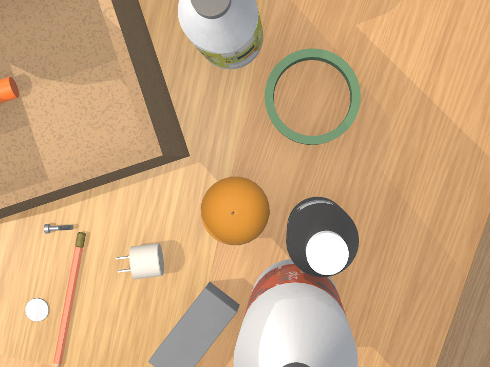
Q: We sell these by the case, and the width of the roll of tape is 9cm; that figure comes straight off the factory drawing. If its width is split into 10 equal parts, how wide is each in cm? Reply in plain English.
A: Going by the figure you gave, it's 0.9 centimetres.
